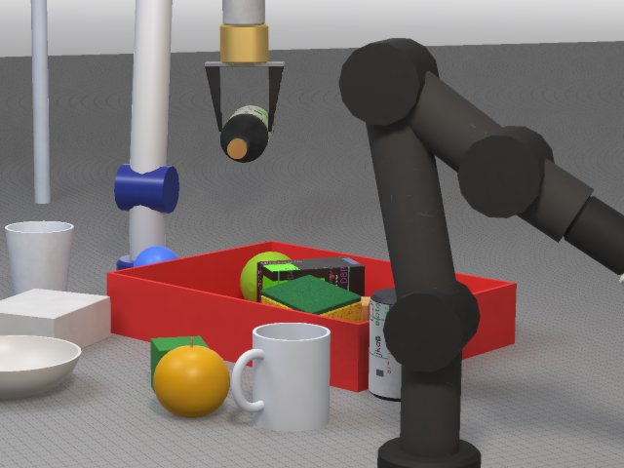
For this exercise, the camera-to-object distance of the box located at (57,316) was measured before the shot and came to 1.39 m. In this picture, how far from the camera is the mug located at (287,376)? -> About 1.19 m.
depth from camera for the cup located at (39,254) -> About 1.53 m.
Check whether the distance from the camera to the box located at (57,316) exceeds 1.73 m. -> No.
